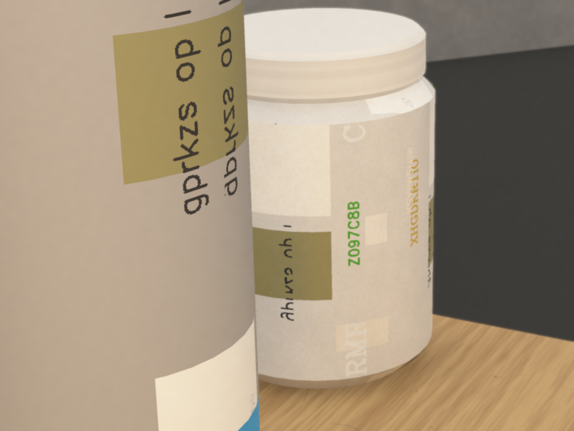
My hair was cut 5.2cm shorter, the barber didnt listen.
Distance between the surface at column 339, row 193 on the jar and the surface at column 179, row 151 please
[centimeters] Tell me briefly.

Straight line: 11.6cm.

